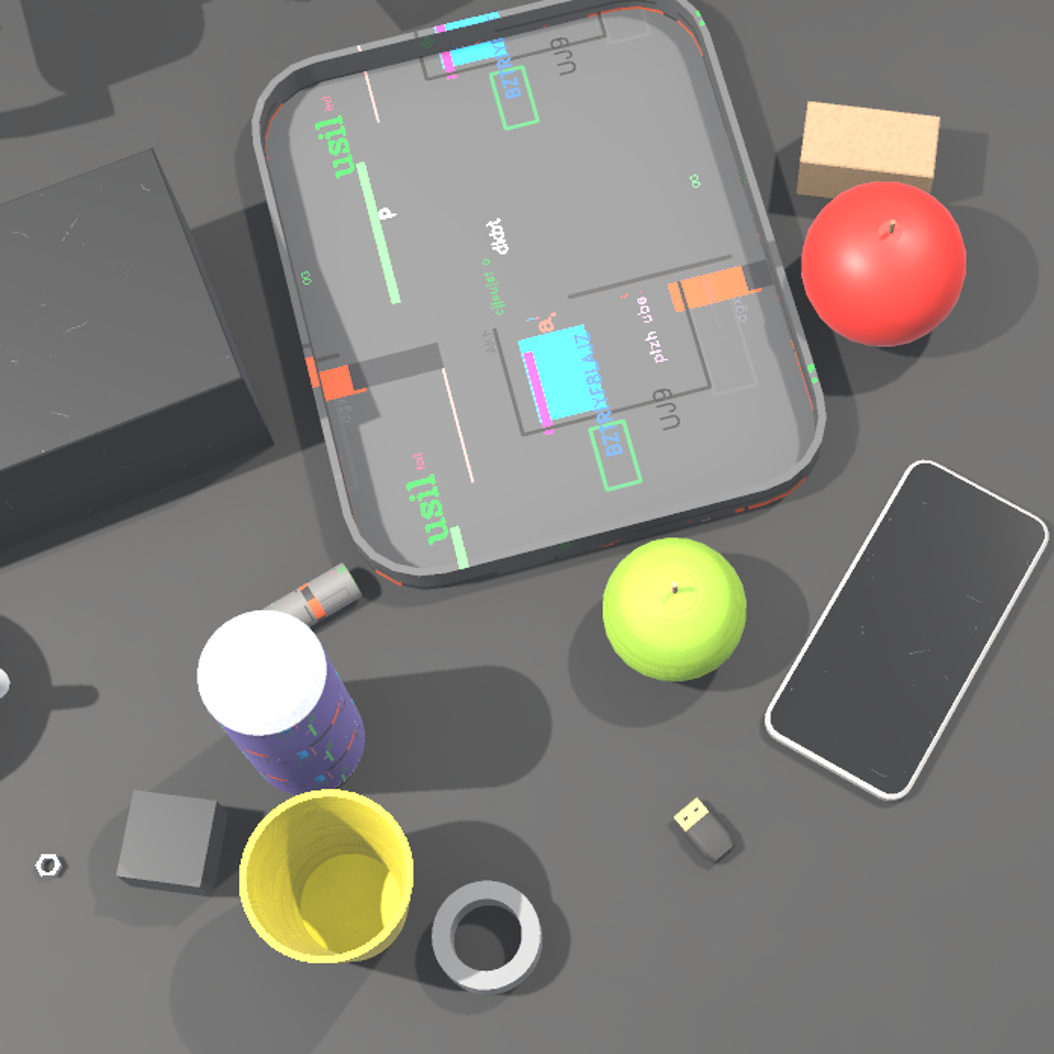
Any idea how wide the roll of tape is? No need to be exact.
about 5 cm
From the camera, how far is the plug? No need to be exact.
about 104 cm
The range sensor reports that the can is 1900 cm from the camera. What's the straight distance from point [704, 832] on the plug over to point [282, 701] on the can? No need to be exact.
about 22 cm
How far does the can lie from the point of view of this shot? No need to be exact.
Roughly 93 cm. The 1900 cm figure must have the wrong number or unit.
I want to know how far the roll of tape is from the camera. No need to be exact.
about 102 cm
